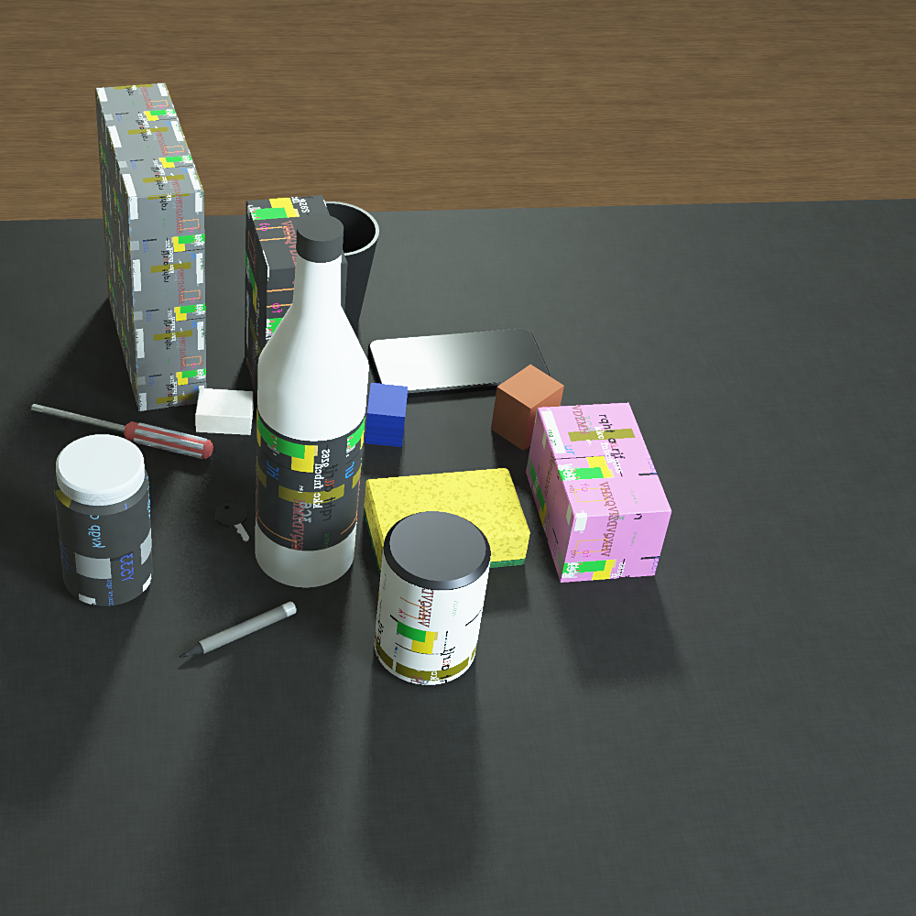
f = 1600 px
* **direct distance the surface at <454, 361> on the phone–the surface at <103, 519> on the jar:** 0.403 metres
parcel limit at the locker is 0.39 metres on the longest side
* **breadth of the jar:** 0.063 metres
